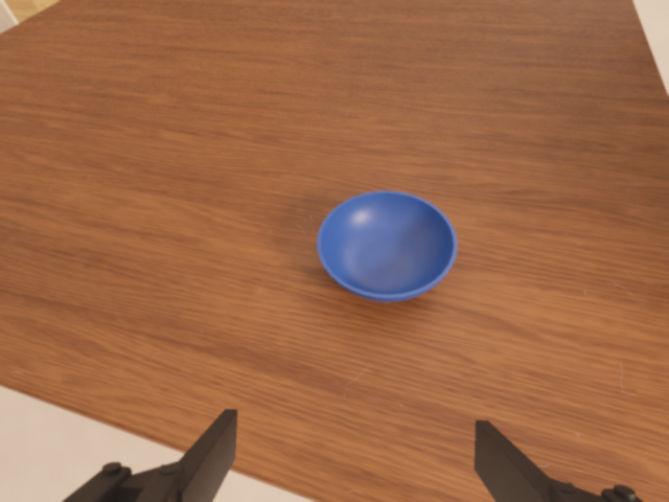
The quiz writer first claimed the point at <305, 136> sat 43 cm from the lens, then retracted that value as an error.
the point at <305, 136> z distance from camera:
48 cm
